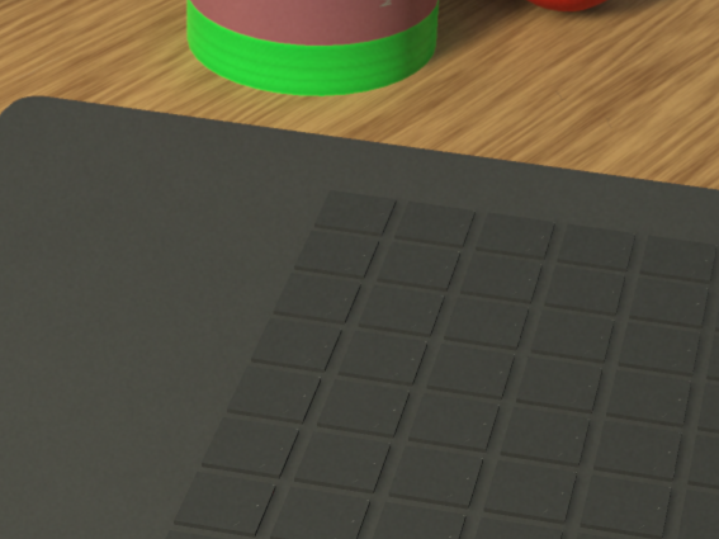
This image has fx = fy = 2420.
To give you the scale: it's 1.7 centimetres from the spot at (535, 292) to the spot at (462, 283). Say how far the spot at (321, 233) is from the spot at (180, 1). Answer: I get 15.5 centimetres.
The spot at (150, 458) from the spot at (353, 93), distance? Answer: I get 18.8 centimetres.
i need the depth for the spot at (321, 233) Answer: 56.8 centimetres.
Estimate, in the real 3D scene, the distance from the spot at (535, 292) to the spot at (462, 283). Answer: According to the information above, 1.7 centimetres.
